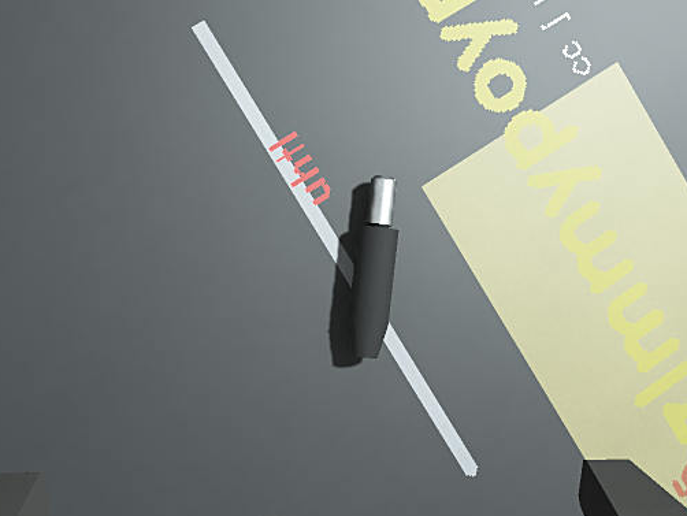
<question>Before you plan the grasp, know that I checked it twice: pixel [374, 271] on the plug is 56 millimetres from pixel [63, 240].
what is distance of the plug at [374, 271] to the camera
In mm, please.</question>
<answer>The plug at [374, 271] is at a depth of 148 millimetres.</answer>
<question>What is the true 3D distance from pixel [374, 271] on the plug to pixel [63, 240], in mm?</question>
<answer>Taking depth into account, pixel [374, 271] on the plug and pixel [63, 240] are 56 millimetres apart.</answer>
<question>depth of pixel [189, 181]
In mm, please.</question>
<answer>Measured from the camera, pixel [189, 181] is 148 millimetres away.</answer>
